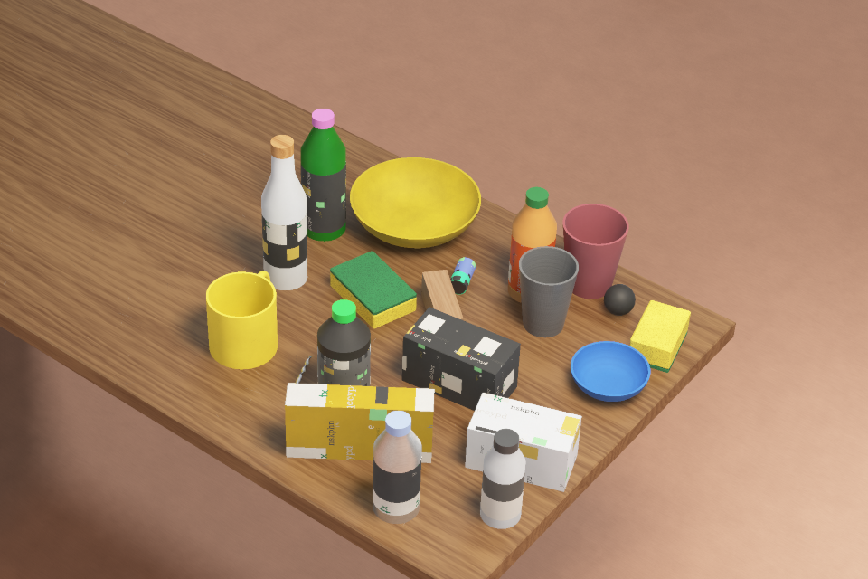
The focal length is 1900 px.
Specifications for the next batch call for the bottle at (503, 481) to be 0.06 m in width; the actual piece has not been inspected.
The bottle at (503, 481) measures 0.05 m across.
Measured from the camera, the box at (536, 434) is 2.31 m away.
